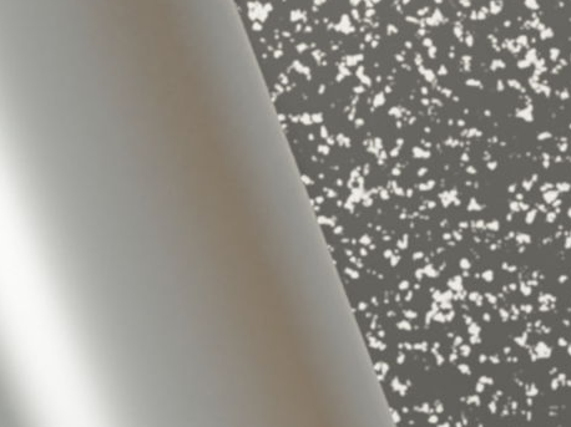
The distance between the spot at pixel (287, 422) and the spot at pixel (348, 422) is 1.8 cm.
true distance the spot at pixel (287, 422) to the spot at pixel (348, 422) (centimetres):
1.8
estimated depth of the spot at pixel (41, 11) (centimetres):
47.3
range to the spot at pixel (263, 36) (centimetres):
91.5
